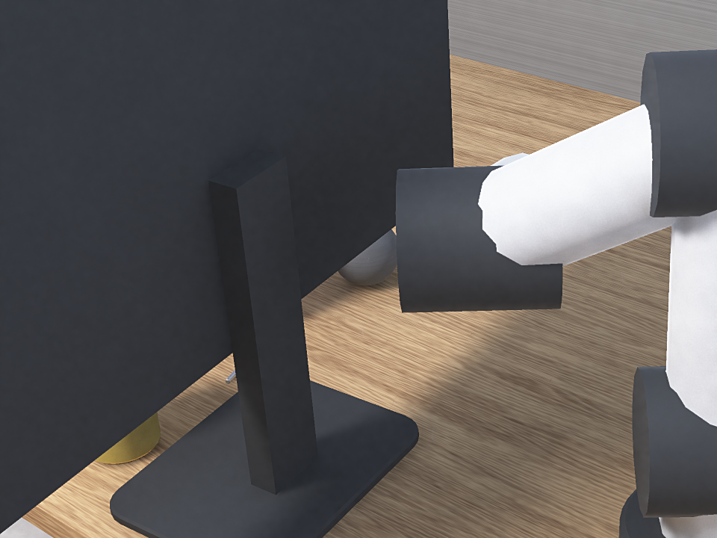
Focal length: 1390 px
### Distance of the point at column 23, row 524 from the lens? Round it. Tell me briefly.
Looks like 202 centimetres.

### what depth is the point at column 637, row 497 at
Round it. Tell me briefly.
I'd estimate 101 centimetres.

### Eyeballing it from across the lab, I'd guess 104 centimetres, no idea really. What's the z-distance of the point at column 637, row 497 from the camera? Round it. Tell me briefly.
The camera is 101 centimetres from the point at column 637, row 497.

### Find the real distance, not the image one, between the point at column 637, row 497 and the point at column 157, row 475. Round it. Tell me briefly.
Close to 38 centimetres.

